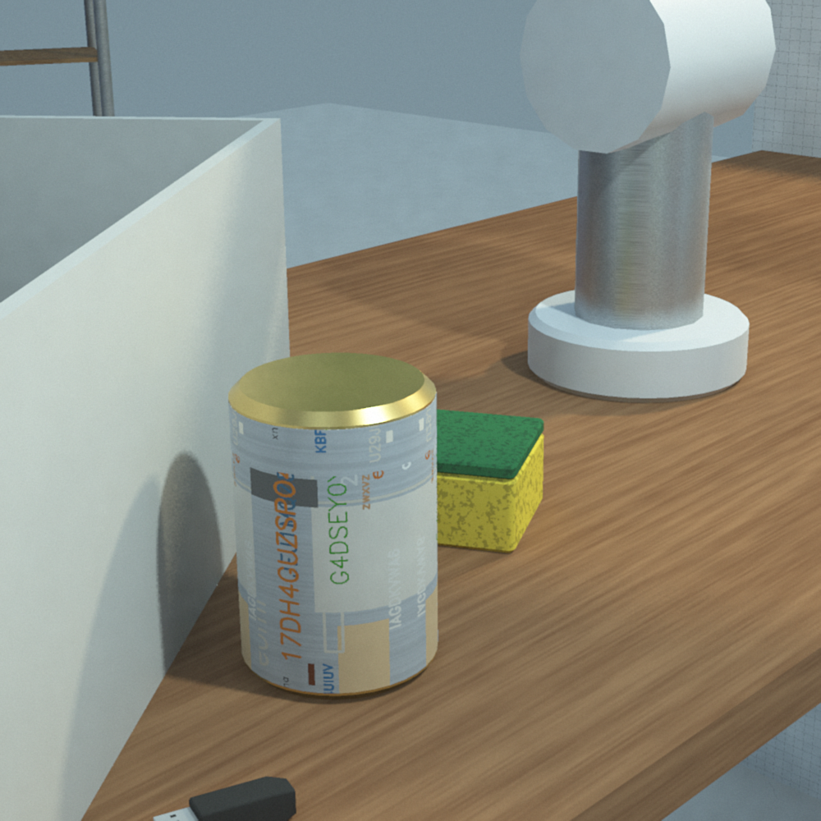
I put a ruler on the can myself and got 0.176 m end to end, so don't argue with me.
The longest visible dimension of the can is 0.176 m.
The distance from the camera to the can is 0.726 m.
